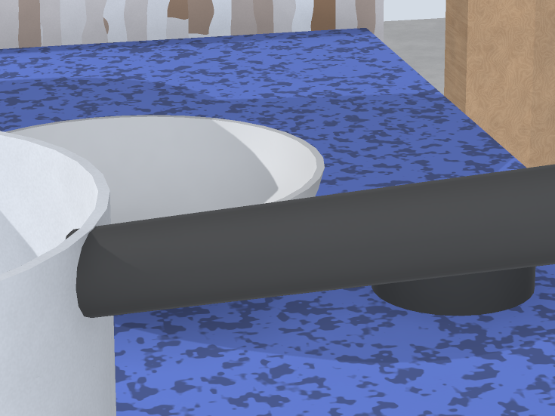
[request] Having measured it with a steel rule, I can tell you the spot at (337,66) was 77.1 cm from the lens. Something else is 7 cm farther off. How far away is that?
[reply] 84.1 cm.
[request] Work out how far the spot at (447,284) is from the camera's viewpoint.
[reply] Approximately 45.6 cm.
